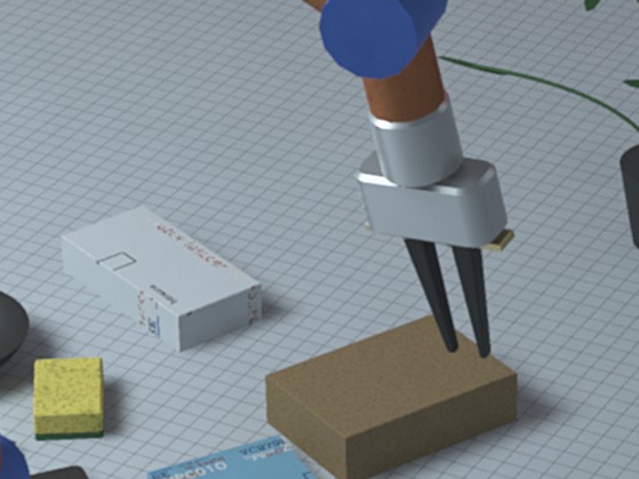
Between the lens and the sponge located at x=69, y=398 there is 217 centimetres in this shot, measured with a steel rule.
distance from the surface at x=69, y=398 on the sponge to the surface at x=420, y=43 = 60 centimetres
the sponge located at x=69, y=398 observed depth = 217 centimetres
